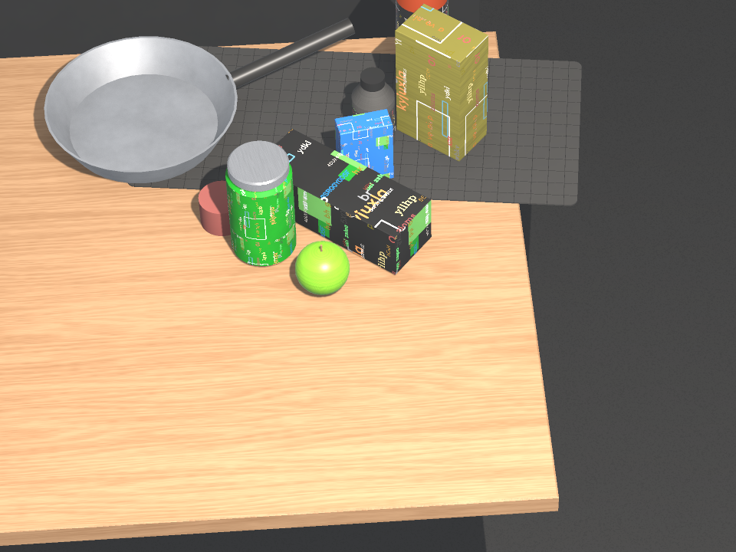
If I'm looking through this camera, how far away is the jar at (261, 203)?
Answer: approximately 297 centimeters
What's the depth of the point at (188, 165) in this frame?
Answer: approximately 313 centimeters
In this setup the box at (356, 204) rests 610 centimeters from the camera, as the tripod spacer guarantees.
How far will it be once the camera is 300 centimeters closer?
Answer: 310 centimeters
